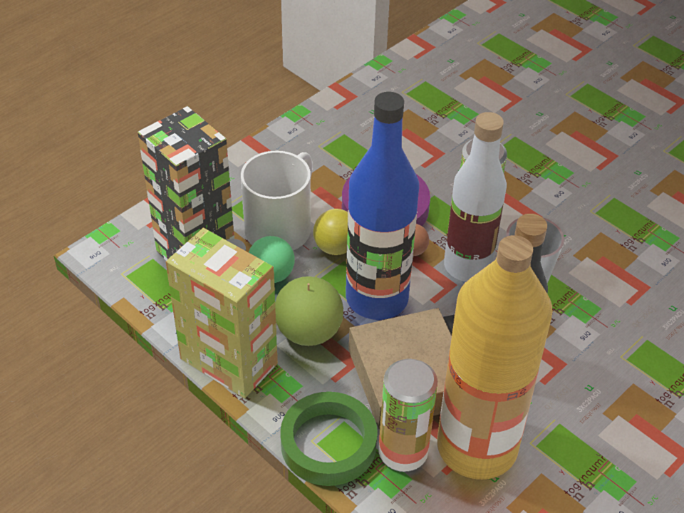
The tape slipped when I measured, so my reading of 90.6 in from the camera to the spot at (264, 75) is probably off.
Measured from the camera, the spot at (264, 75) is 120.6 in away.
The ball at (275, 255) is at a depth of 51.5 in.
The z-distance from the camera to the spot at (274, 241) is 51.9 in.
